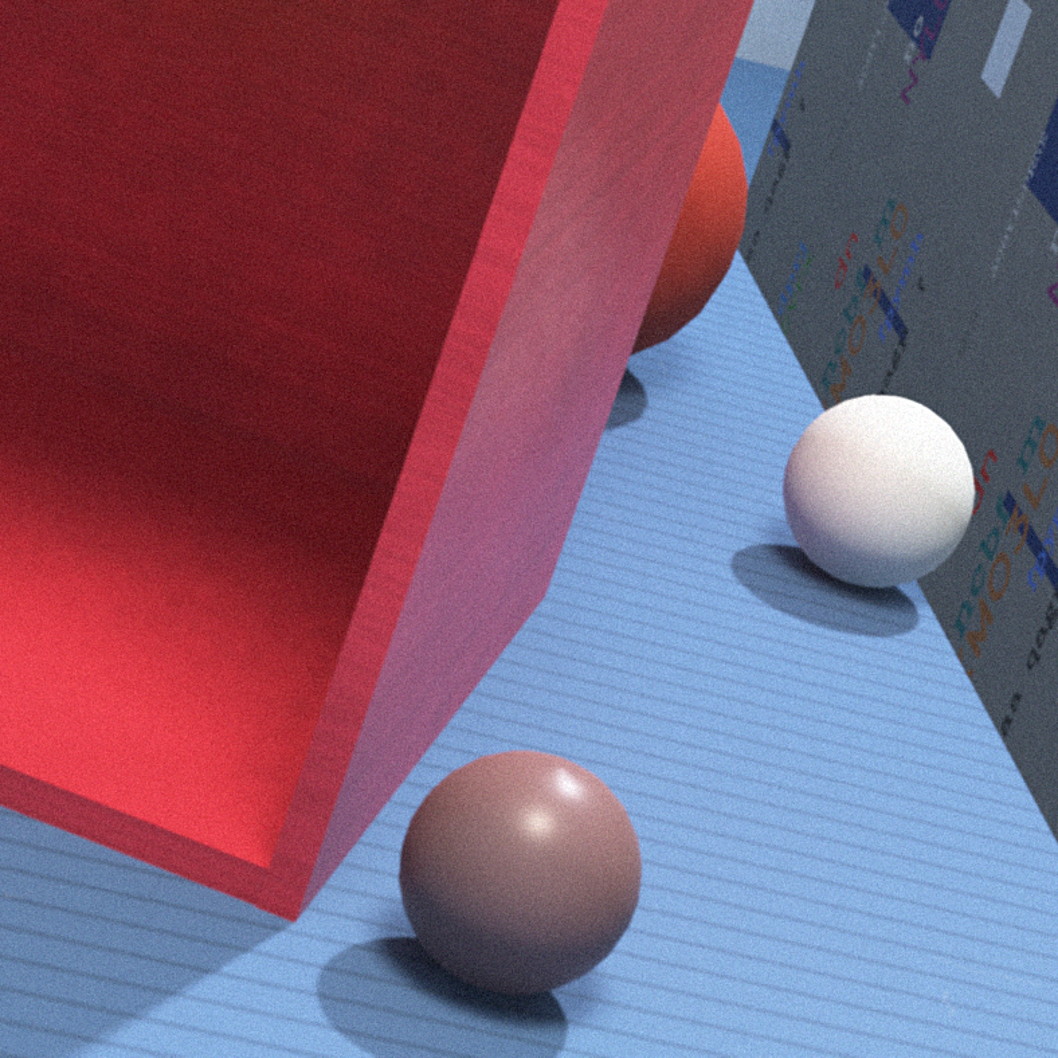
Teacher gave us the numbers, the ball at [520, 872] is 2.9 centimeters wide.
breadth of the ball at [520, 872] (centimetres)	2.9
